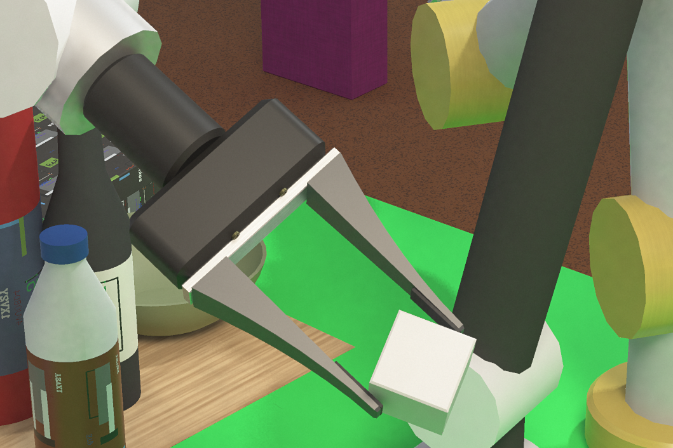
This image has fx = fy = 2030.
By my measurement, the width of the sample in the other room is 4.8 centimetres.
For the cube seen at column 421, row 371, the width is 4.2 centimetres.
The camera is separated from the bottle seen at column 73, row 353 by 127.6 centimetres.
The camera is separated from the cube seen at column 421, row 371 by 99 centimetres.
